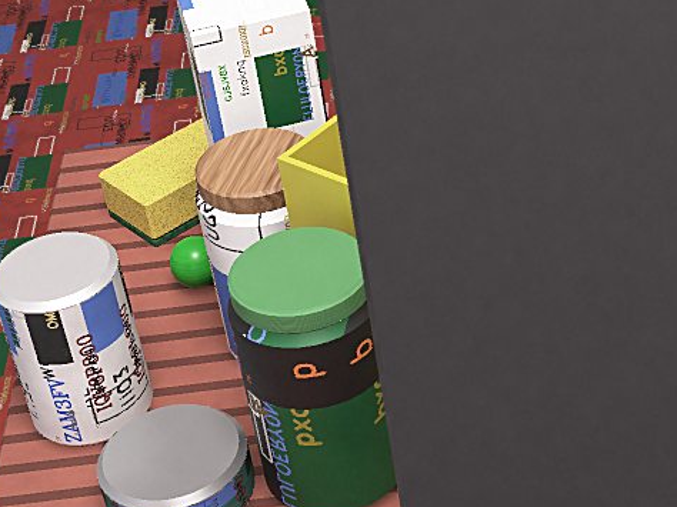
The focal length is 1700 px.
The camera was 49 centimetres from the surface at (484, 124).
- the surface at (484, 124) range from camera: 49 centimetres.
